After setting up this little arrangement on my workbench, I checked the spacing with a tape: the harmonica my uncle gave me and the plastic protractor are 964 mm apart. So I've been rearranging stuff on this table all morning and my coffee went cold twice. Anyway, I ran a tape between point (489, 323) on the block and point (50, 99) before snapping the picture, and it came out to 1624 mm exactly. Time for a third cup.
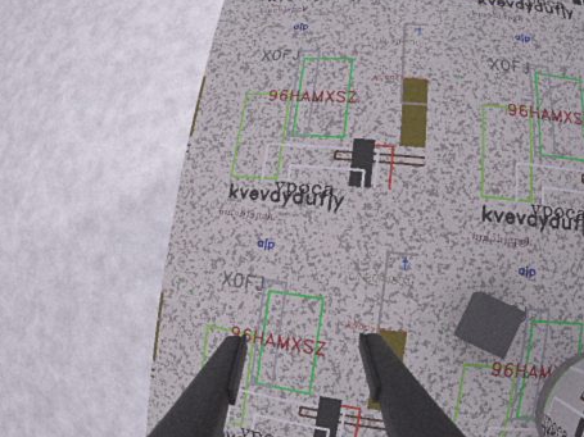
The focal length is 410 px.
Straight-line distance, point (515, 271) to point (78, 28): 1726 mm.
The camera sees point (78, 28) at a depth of 1393 mm.
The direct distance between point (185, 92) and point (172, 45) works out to 206 mm.
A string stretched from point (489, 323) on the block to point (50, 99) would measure 1624 mm.
